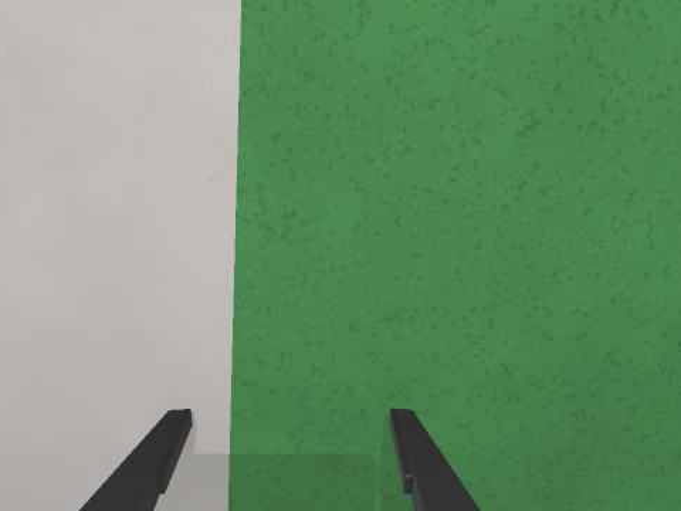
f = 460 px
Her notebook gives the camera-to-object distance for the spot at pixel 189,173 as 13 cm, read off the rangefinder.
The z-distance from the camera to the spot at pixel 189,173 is 13 cm.
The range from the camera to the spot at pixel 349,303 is 14.4 cm.
